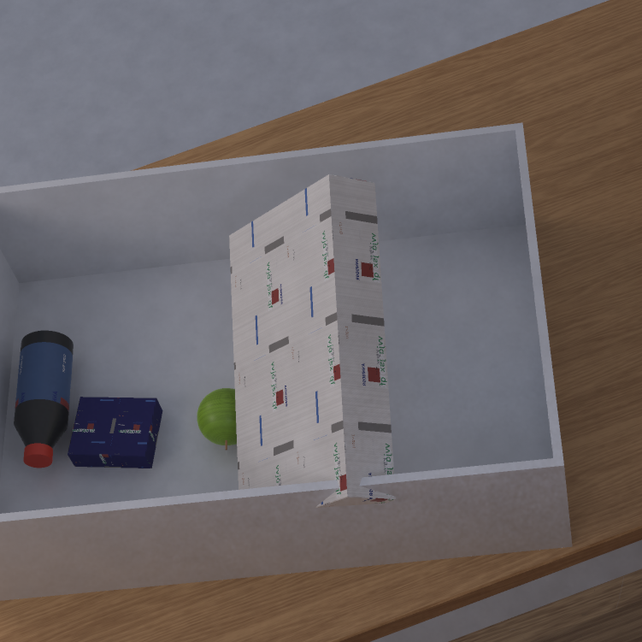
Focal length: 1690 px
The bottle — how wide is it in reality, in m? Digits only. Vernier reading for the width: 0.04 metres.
0.04
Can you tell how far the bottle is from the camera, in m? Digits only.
1.29
